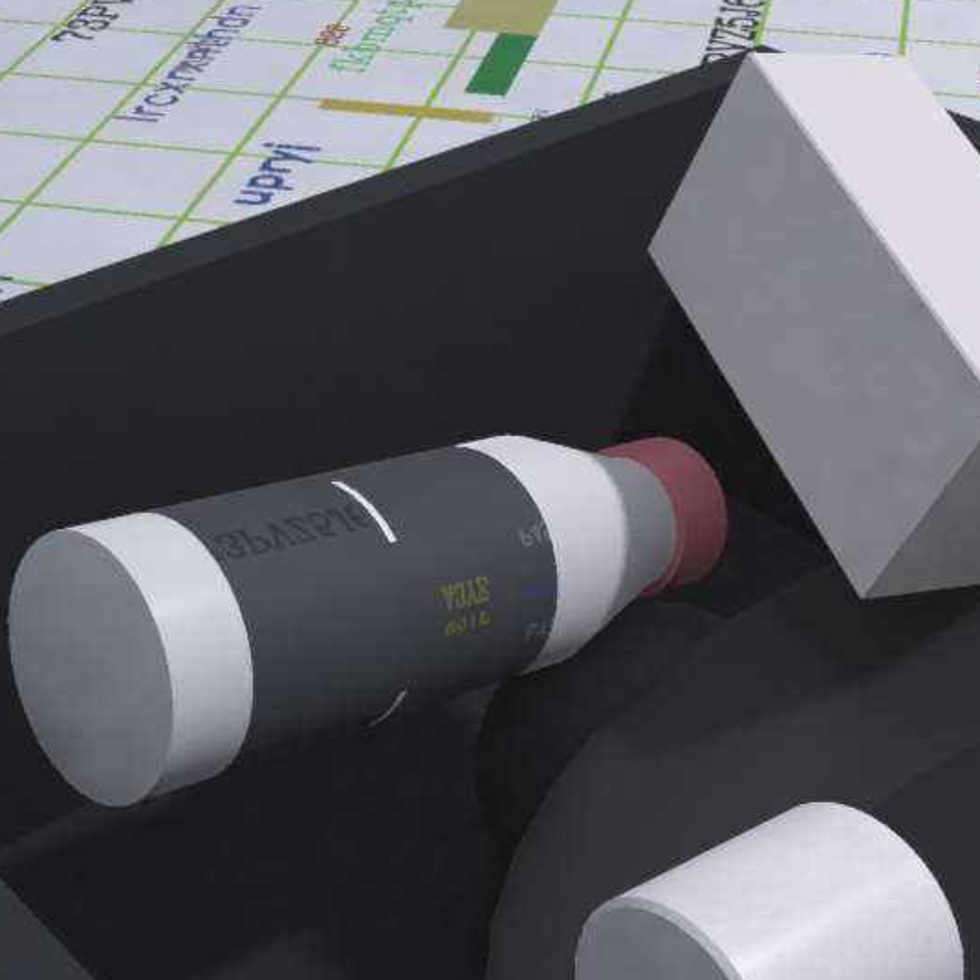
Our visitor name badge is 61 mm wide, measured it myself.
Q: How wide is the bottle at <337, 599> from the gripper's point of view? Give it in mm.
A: 41
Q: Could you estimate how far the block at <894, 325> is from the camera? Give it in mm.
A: 320
